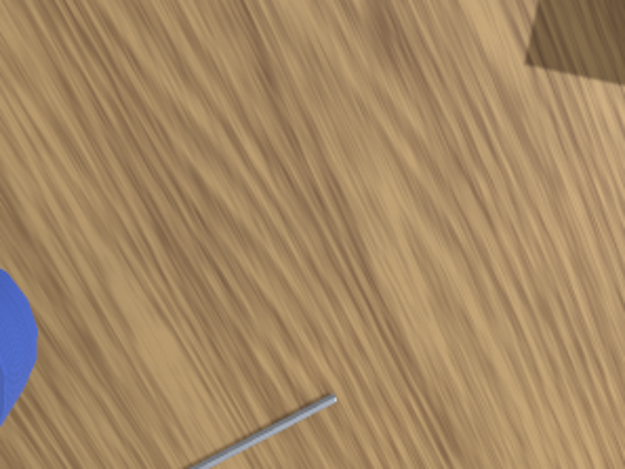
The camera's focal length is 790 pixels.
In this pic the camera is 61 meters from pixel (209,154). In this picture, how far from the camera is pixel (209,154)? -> 61 meters can't be right. It looks like about 0.236 meters.
